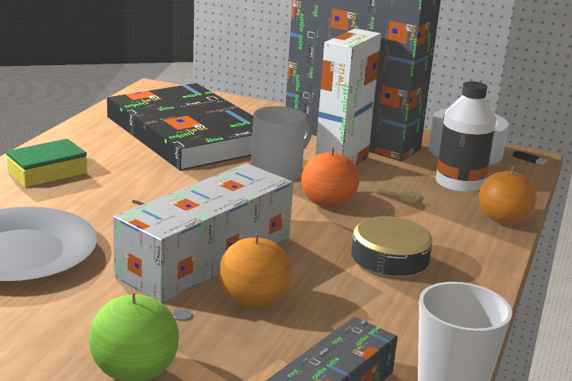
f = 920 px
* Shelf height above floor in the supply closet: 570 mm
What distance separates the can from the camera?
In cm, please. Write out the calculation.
Actual span ≈ 8.3 cm
Endpoints: (352, 243), (430, 251)
Apparent span = sqrt((430 - 352)^2 + (251 - 243)^2) = 78 px
Depth = focal length * actual span / apparent span = 920 * 8.3 / 78 = 97.9 cm
